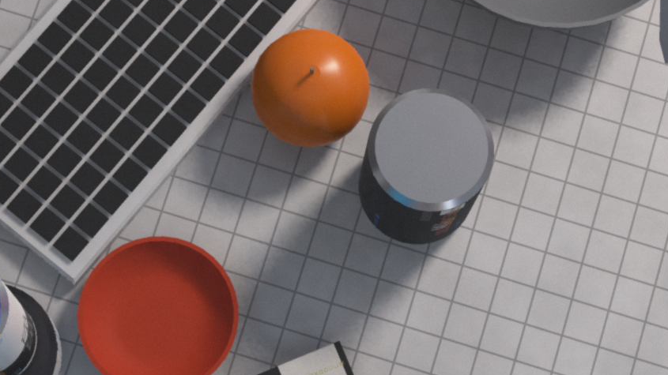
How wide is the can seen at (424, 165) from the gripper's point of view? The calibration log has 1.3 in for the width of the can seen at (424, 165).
1.3 in.
